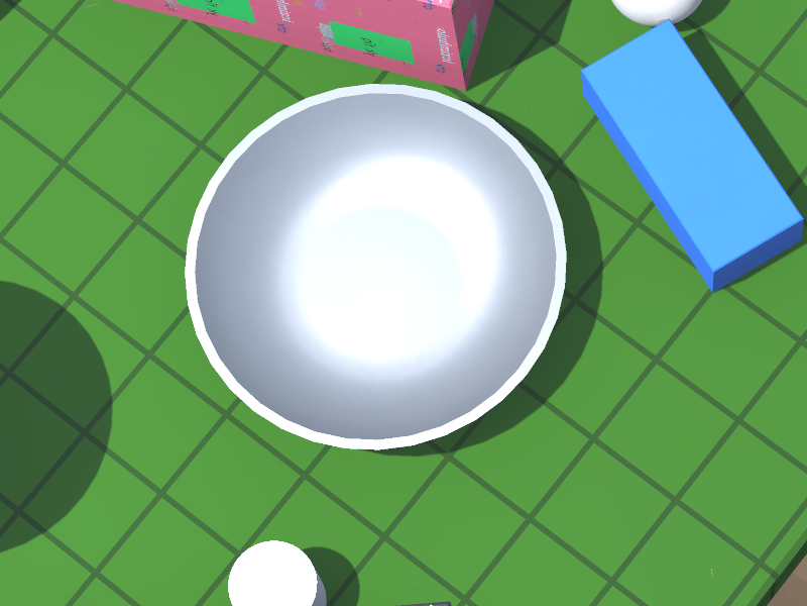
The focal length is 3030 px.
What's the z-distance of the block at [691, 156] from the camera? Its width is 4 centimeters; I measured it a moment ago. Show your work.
Real size = 4.0 cm (as stated)
Endpoints: (643, 186), (739, 123)
Apparent size = √((739 − 643)² + (186 − 123)²) = 115 px
Distance from the camera = focal length × real size ÷ apparent size = 3030 × 4.0 ÷ 115 = 105.4 cm
